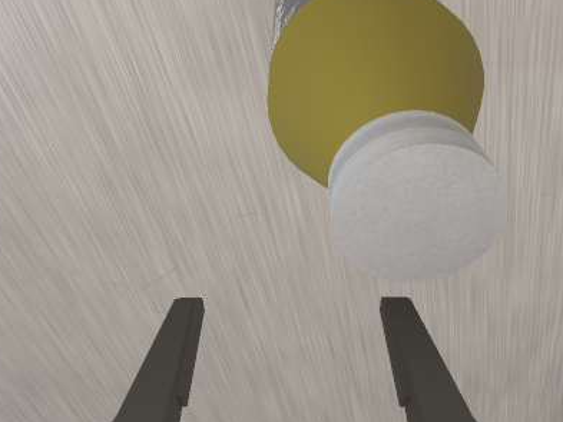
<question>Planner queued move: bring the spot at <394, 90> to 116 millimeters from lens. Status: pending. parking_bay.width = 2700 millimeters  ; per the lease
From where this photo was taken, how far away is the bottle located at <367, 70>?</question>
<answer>About 99 millimeters.</answer>
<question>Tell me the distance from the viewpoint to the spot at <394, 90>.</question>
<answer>About 95 millimeters.</answer>
